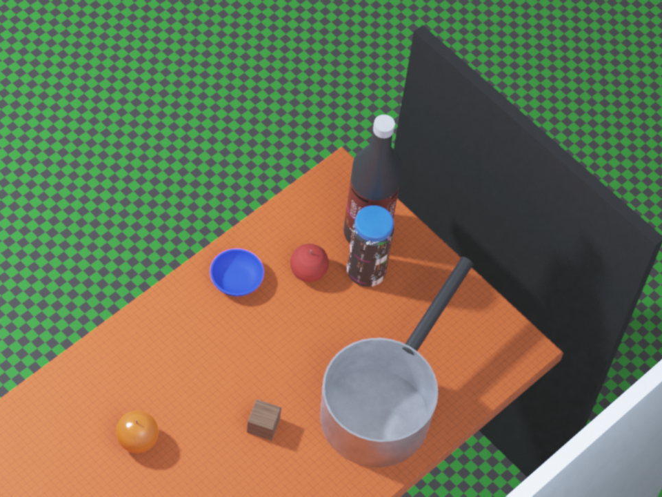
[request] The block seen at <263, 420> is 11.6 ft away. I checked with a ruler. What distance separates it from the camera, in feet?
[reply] The stated value is 11.6 ft.
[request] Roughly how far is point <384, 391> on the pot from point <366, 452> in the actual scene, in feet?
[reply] It comes to 0.6 ft.
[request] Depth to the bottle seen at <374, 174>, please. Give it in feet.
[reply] The depth is 11.8 ft.
